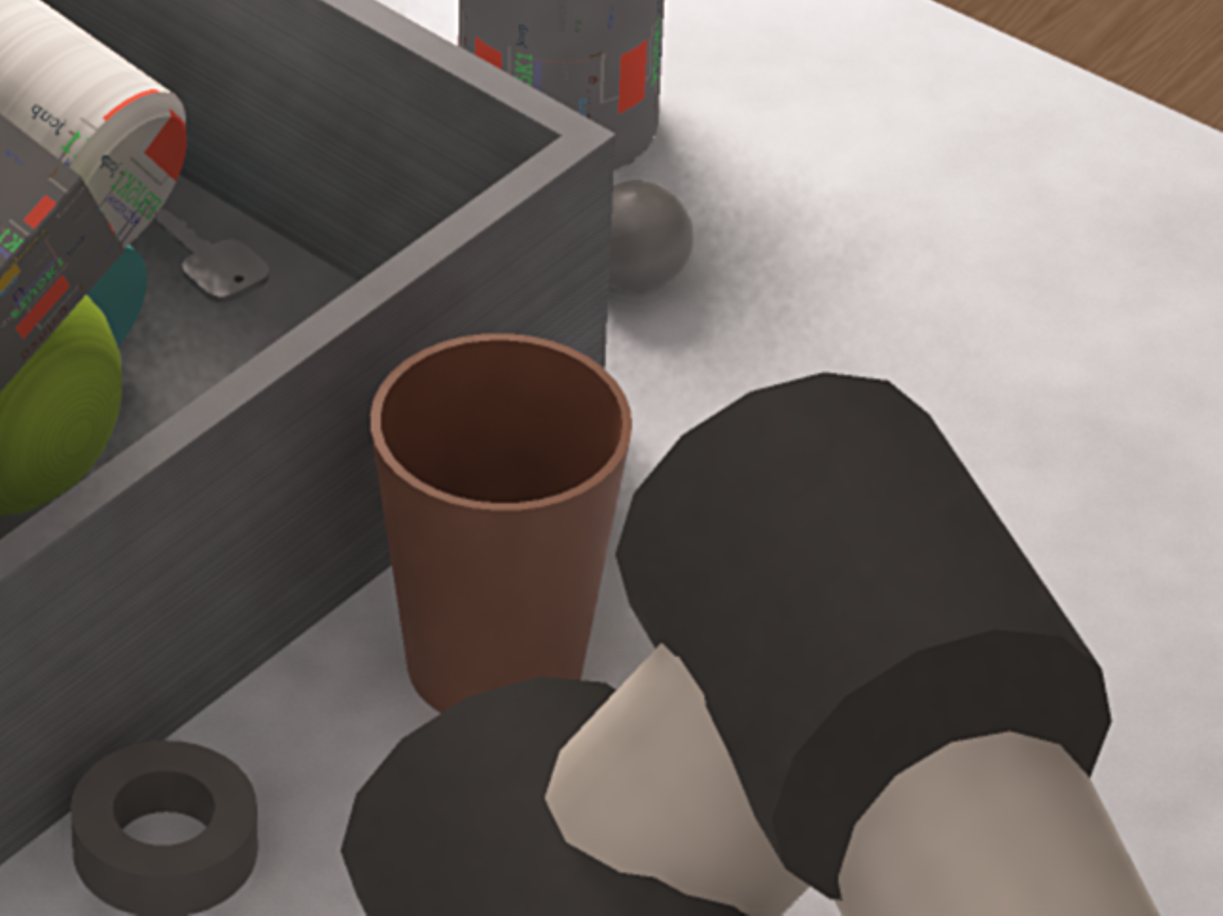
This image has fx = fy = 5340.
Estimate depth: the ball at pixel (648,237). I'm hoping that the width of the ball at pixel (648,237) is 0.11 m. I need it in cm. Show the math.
Real size ~ 2.9 cm
Edge pixels: (612, 235), (692, 239)
Size in the image = sqrt((692 - 612)**2 + (239 - 235)**2) = 80 px
Distance from the camera = focal length * real size / size in the image = 5340 * 2.9 / 80 = 193.6 cm
